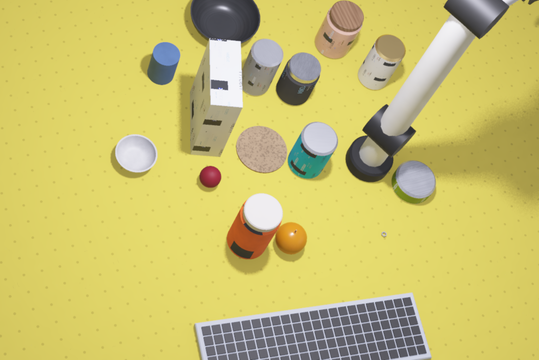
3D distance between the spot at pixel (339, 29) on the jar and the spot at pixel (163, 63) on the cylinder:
0.4 metres.
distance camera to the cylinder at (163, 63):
2.2 metres.
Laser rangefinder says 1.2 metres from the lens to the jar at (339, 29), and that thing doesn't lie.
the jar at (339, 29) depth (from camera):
1.2 metres.
